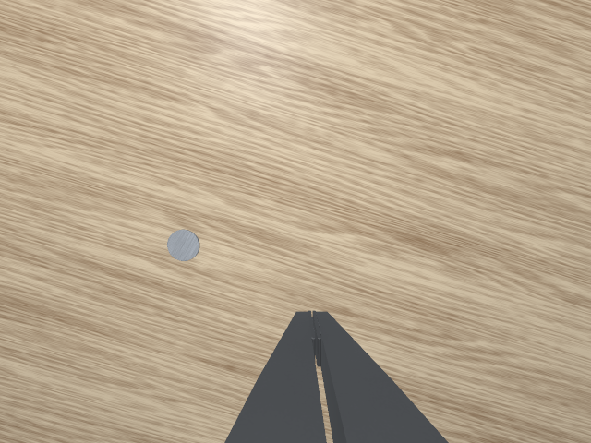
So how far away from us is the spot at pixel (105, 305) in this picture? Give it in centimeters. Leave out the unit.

16.8

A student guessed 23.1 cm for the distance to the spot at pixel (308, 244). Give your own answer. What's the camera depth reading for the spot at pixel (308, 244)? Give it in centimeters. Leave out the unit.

16.3

